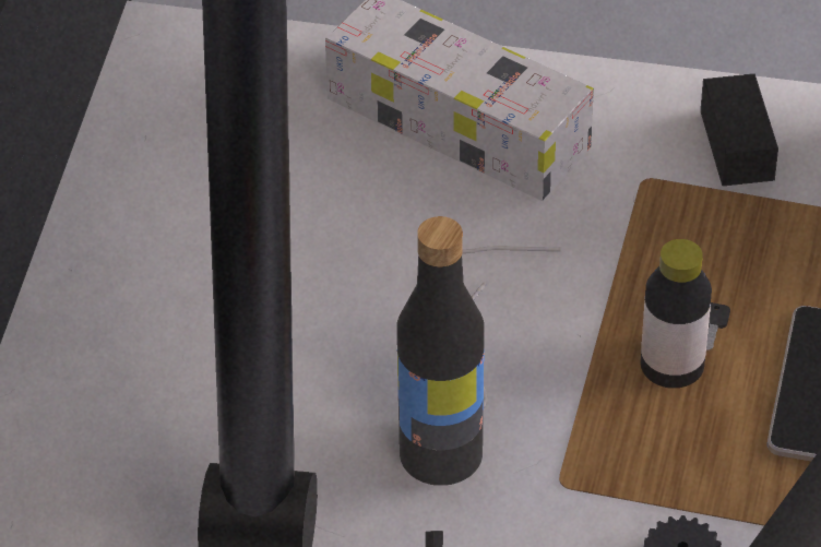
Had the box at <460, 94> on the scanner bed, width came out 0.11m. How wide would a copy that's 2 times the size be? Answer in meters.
That comes to 0.22m.

